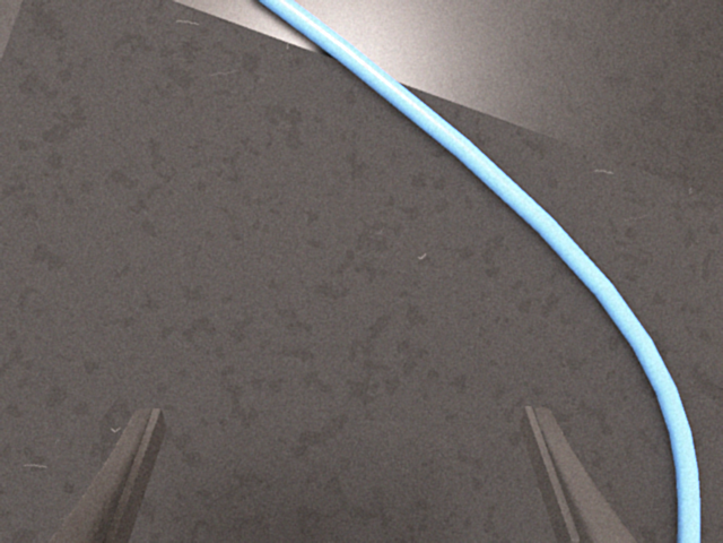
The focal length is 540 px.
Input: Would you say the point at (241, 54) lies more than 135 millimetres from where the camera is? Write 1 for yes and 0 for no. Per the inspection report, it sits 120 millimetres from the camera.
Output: 0
